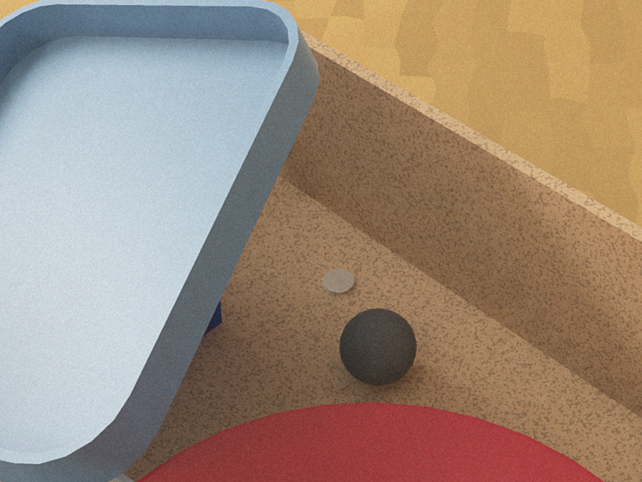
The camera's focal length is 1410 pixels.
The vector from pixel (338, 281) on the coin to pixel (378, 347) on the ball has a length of 8.6 centimetres.
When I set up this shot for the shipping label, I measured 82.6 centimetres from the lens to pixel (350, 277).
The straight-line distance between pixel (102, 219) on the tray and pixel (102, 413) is 11.4 centimetres.
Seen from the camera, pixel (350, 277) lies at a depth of 82.6 centimetres.
